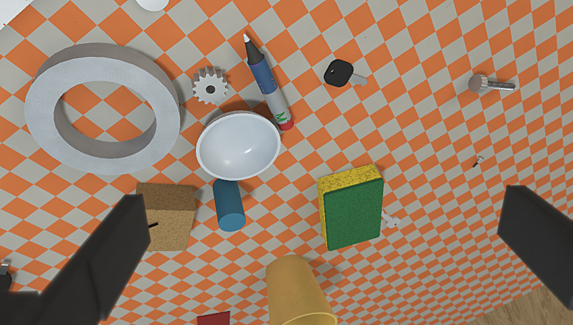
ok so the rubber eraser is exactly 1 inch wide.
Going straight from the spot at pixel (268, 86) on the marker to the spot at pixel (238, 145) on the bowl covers 3 inches.
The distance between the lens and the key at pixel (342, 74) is 14 inches.
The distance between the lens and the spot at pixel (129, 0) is 11 inches.
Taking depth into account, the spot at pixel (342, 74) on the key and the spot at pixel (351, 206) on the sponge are 6 inches apart.
